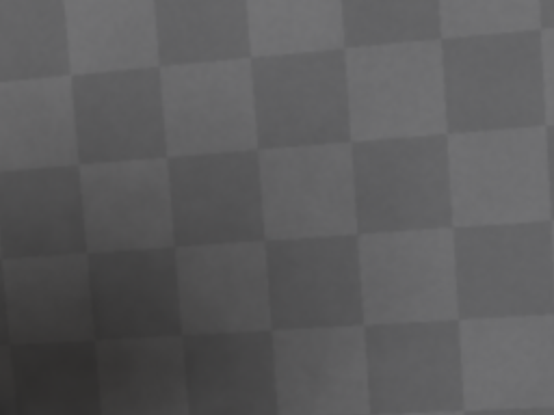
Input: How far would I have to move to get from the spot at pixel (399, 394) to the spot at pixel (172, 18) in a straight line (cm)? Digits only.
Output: 5.3
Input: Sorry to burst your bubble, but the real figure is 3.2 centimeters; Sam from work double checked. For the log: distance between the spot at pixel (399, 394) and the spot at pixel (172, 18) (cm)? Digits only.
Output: 3.2
